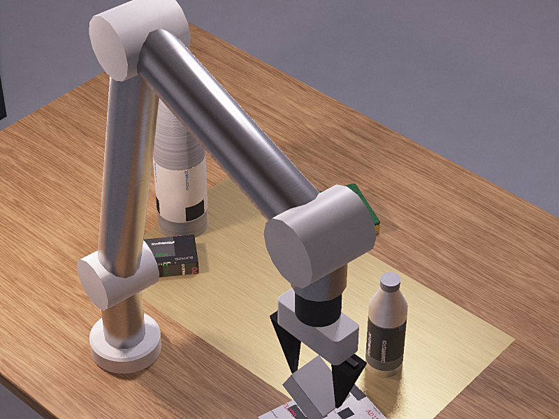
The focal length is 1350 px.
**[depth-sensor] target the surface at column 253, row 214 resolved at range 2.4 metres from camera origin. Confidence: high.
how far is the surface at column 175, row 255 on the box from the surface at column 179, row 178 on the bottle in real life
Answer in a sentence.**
Between the surface at column 179, row 178 on the bottle and the surface at column 175, row 255 on the box, the distance is 0.13 metres.

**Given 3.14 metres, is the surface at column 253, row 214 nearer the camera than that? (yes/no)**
Yes

